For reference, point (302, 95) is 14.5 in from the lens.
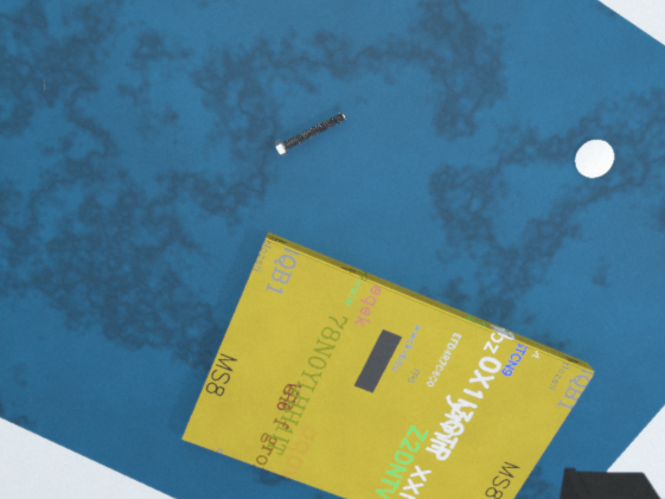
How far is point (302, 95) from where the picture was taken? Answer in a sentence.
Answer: No need to estimate: it's 14.5 in.
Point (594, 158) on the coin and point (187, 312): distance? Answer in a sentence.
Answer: I get 10.7 in.
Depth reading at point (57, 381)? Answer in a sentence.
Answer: The depth is 17.1 in.
